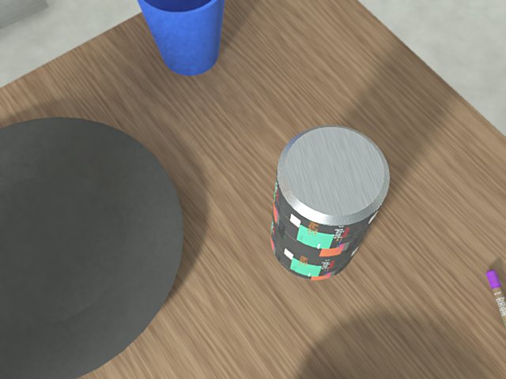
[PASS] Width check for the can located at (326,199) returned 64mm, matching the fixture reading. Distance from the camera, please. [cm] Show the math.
True size ≈ 6.4 cm (given)
Edges: (276, 176), (369, 226)
Apparent size = √((369 - 276)² + (226 - 176)²) = 106 px
Focal length ≈ 550 px
Distance = focal length · true size / apparent size = 550 · 6.4 / 106 = 33.2 cm
